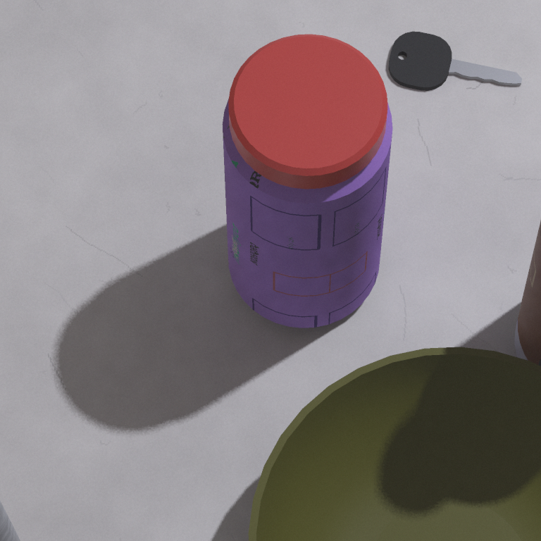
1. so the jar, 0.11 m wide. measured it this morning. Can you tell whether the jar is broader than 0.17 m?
Nope
